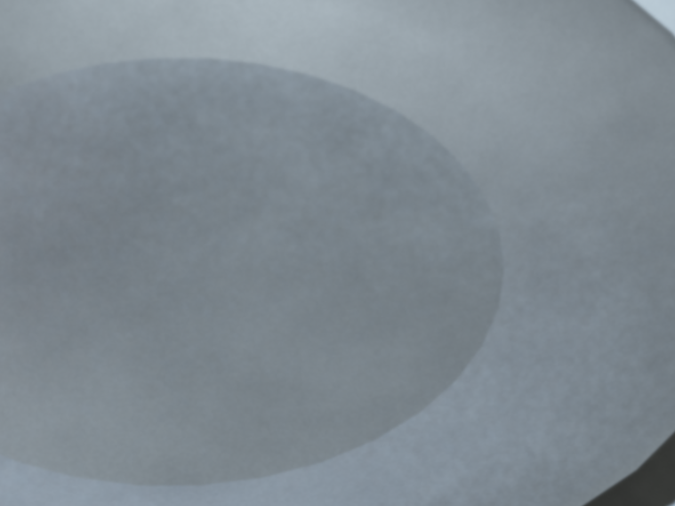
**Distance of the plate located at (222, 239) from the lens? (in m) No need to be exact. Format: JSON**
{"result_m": 0.51}

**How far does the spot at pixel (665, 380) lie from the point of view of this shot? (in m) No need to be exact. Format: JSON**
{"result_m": 0.46}

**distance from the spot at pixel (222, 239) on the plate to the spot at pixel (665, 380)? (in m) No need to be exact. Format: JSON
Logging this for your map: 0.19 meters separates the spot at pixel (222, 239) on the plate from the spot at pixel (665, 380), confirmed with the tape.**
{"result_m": 0.19}

